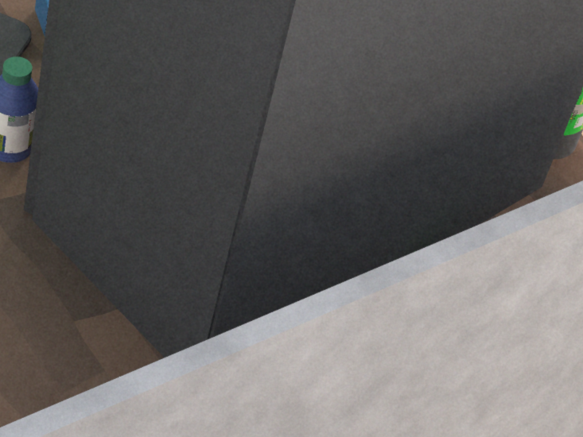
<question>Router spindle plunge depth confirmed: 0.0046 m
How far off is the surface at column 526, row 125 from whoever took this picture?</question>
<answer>2.05 m.</answer>
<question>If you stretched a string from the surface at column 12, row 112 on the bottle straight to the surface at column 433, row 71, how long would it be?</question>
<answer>0.48 m.</answer>
